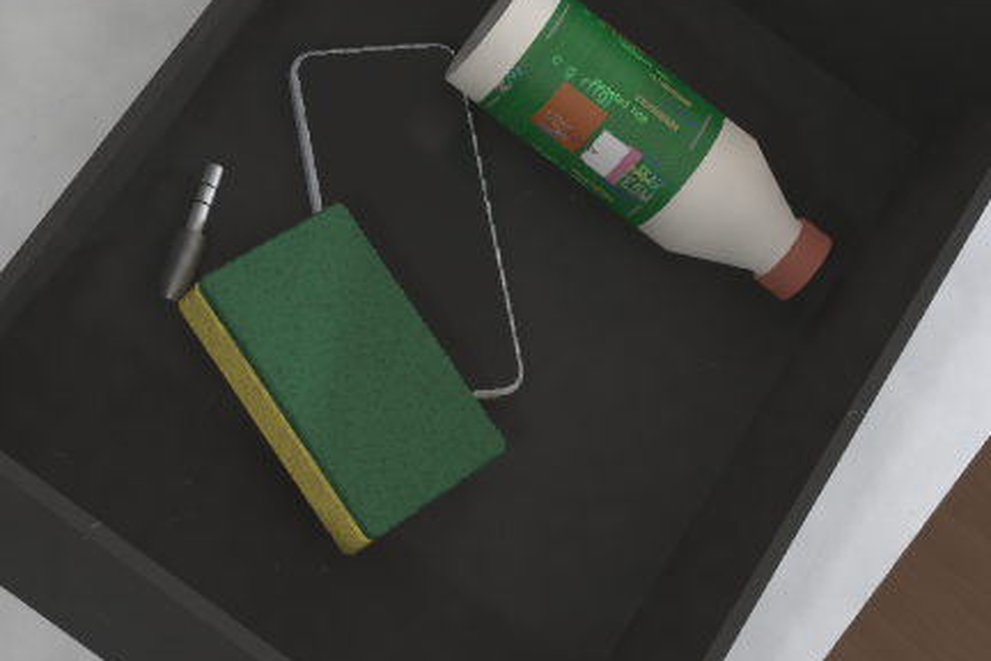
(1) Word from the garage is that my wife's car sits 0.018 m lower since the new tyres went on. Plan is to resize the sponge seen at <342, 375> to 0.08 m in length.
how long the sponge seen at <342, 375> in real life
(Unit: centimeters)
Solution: 10.9
